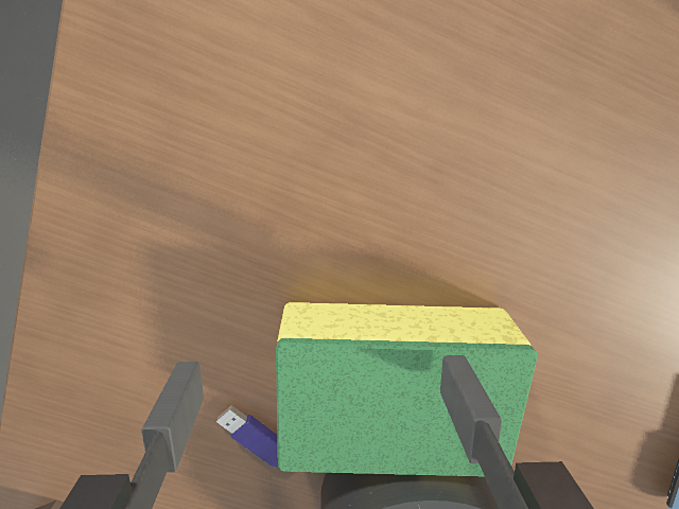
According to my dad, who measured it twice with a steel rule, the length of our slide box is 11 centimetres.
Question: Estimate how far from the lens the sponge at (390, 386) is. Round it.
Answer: That's 20 centimetres.

